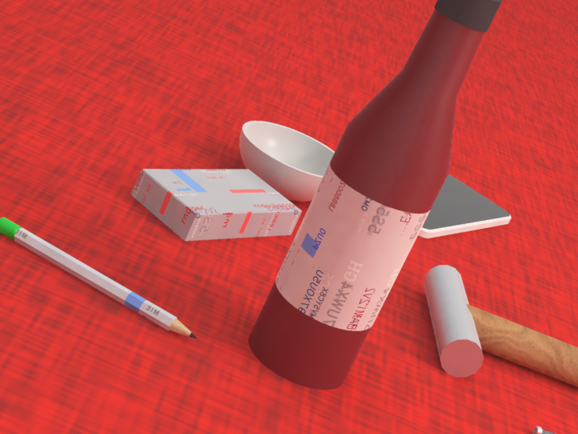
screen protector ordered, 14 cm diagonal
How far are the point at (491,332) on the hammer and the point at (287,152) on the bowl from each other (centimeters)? Straight line: 24.3 cm.
